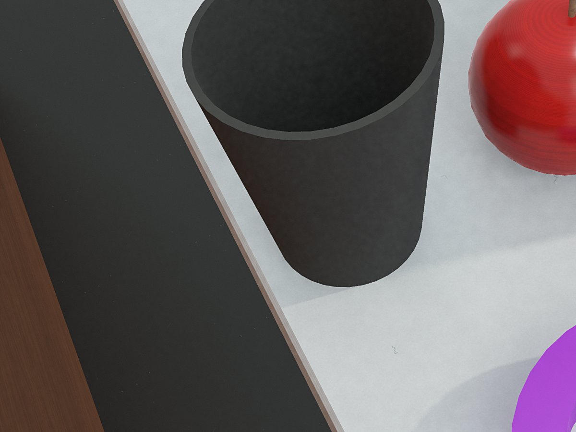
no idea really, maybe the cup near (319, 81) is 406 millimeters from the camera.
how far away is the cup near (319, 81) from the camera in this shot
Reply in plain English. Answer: Its depth is about 378 millimeters.
